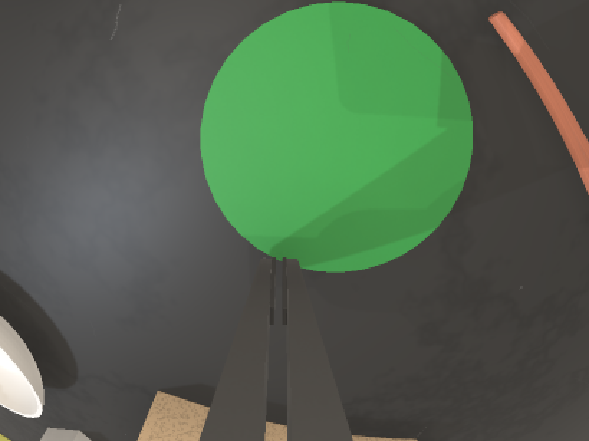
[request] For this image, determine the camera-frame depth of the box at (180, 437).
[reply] 140 mm
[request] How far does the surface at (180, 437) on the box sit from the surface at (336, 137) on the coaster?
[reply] 155 mm
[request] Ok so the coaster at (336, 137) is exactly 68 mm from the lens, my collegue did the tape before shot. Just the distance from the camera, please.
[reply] 68 mm
